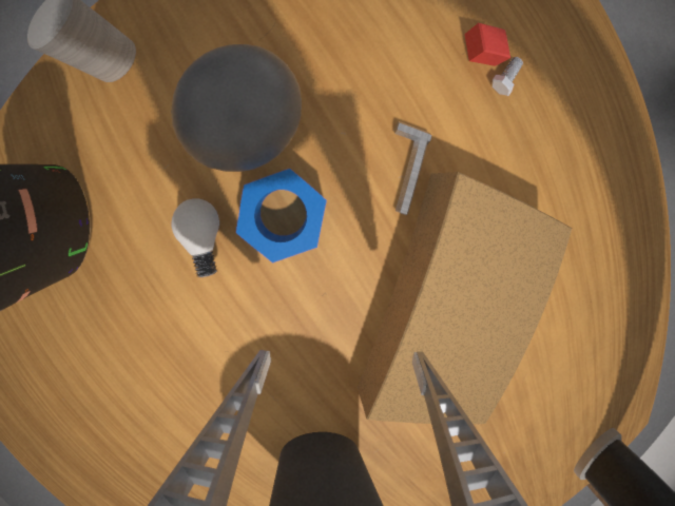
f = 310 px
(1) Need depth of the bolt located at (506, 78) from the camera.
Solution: around 141 millimeters
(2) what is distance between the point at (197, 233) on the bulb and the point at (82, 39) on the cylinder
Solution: around 113 millimeters
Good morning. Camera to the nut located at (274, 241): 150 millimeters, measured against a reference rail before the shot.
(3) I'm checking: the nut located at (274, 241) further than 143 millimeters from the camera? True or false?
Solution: true
